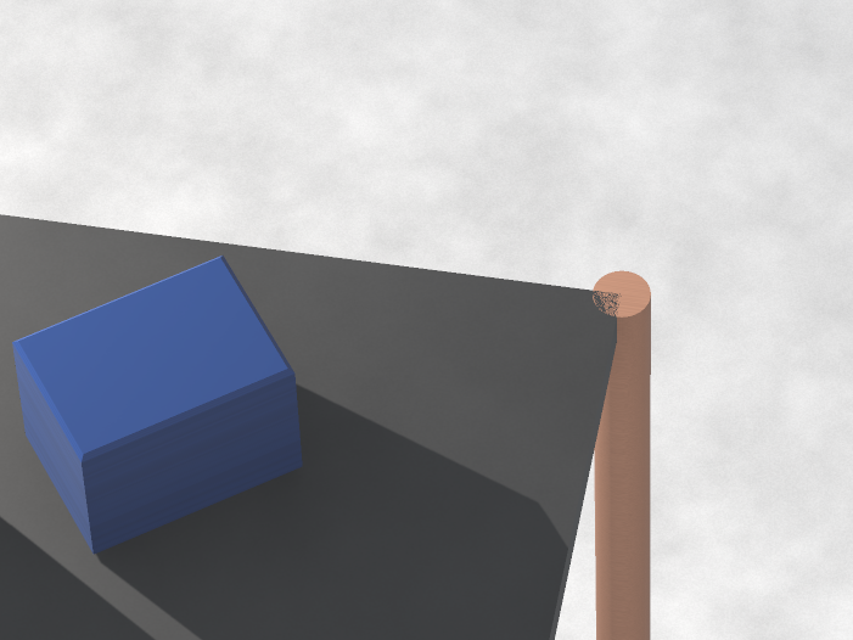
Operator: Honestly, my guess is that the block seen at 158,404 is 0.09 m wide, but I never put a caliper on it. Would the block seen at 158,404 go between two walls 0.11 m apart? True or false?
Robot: True
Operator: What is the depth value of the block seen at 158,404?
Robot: 1.53 m
